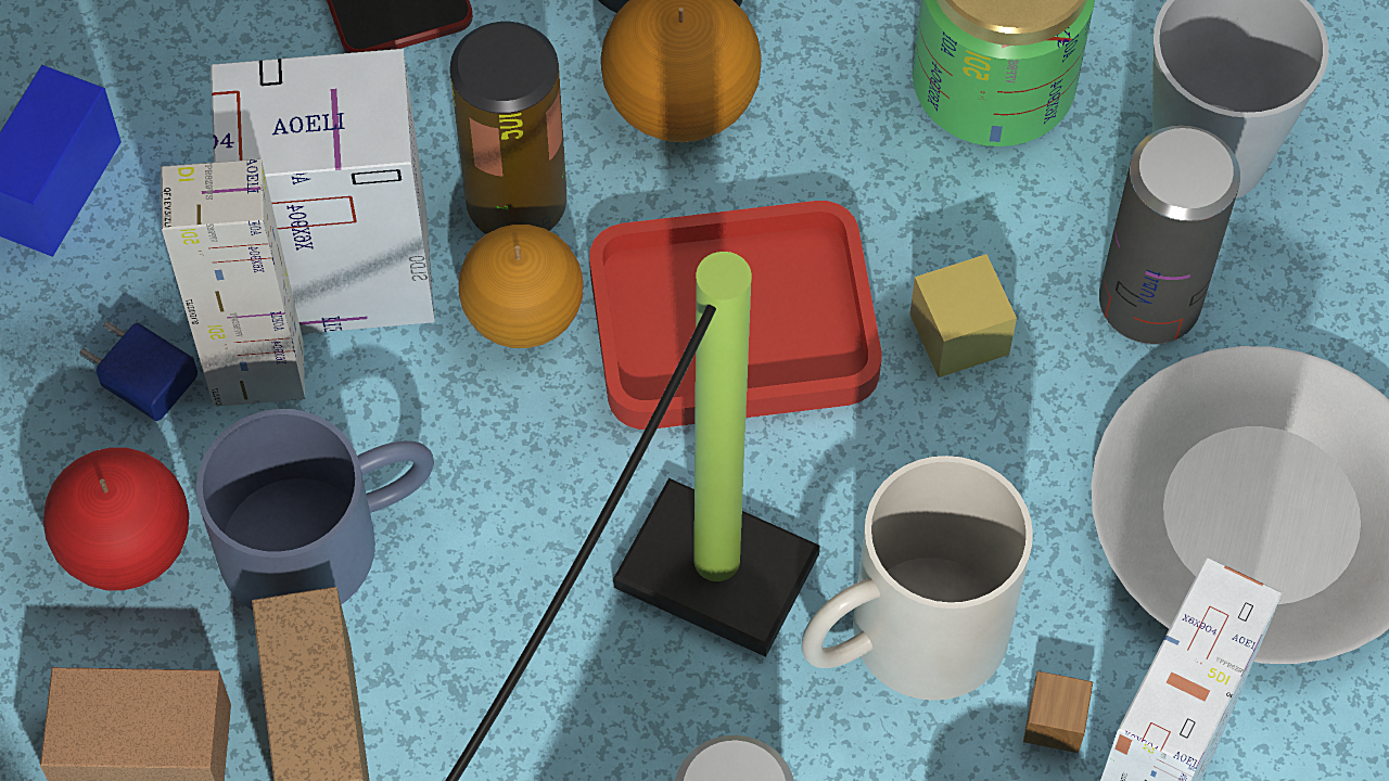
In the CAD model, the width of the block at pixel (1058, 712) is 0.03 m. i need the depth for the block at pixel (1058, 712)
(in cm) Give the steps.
Physical span ~ 3.0 cm (your figure)
Endpoints: (1029, 706), (1086, 717)
Span in the image = sqrt((1086 - 1029)**2 + (717 - 706)**2) = 58 px
Focal length ~ 3140 px
Depth = focal length * physical span / span in the image = 3140 * 3.0 / 58 = 162.4 cm
